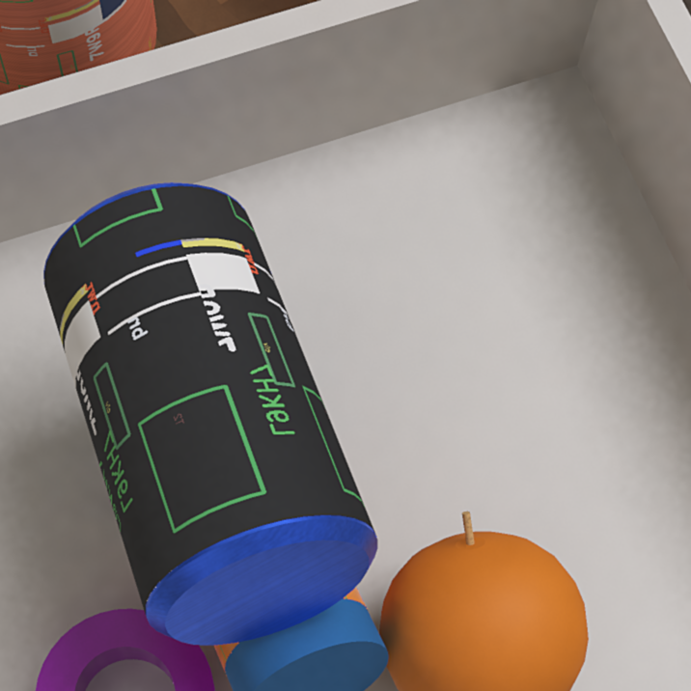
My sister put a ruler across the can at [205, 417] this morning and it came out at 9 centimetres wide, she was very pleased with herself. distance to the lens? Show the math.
True size ≈ 9.0 cm (given)
Endpoints: (95, 453), (309, 368)
Size in the image = √((309 - 95)² + (453 - 368)²) = 230 px
Focal length ≈ 1500 px
Distance from the camera = focal length × true size / size in the image = 1500 × 9.0 / 230 = 58.7 cm
